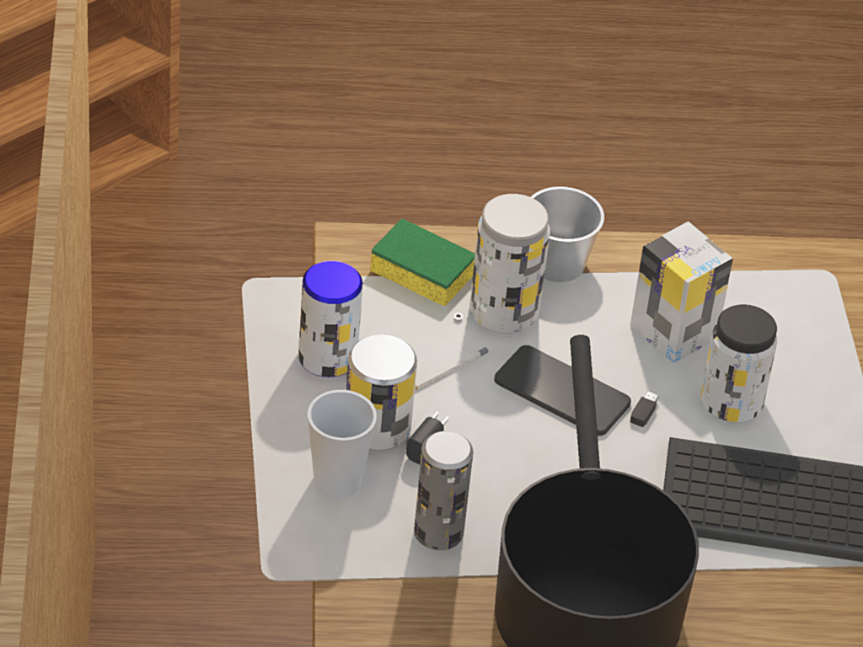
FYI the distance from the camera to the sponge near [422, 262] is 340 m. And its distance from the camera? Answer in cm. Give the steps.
340 m can't be right, so I'll go by the picture.
Actual size ≈ 7.3 cm
Edge pixels: (409, 289), (435, 234)
Size in pixels = √((435 - 409)² + (289 - 234)²) = 61 px
Focal length ≈ 2990 px
Distance from the camera = focal length × actual size / size in pixels = 2990 × 7.3 / 61 = 357.8 cm
